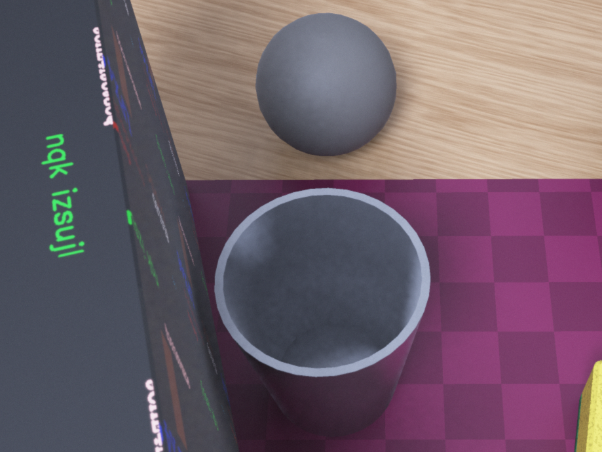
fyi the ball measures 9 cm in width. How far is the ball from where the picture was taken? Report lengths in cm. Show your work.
True size ≈ 9.0 cm (as stated)
Edge pixels: (255, 84), (395, 84)
Apparent size = 395 - 255 = 140 px
Focal length ≈ 960 px
Depth = focal length * true size / apparent size = 960 * 9.0 / 140 = 61.7 cm
